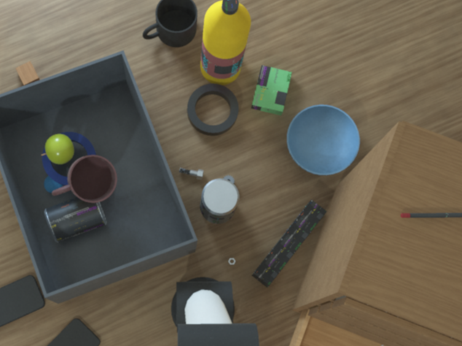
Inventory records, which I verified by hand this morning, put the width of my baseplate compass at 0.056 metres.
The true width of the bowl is 0.15 metres.
